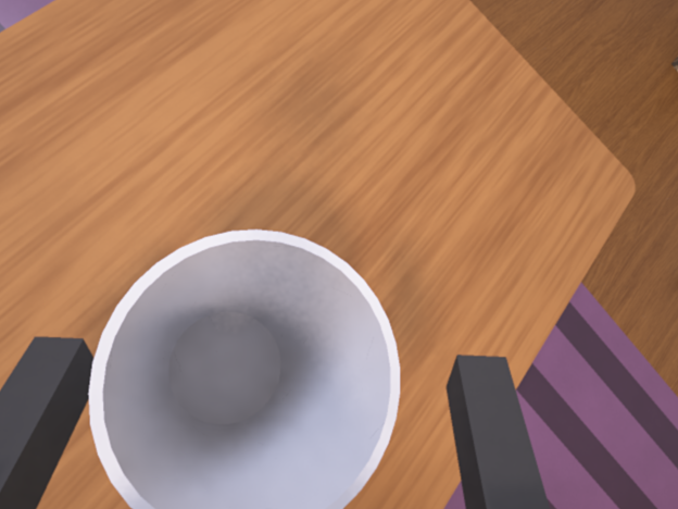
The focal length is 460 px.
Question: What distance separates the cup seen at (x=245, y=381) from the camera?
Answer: Close to 22.2 cm.

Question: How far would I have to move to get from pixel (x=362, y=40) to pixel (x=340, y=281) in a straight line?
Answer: approx 20.4 cm

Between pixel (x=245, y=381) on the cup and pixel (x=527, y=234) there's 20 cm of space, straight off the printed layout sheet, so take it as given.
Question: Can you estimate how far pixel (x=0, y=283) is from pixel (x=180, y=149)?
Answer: I get 10.2 cm.

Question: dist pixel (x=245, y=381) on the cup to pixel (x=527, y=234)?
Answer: I get 20 cm.

